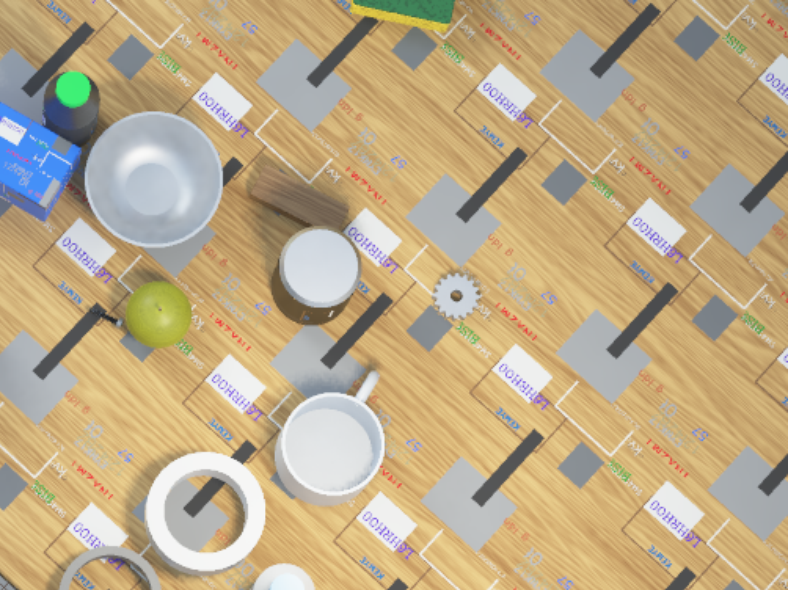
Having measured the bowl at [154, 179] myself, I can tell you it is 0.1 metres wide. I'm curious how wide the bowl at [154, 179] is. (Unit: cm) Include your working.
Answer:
Physical size = 10.0 cm (given)
So the width is 10.0 cm.
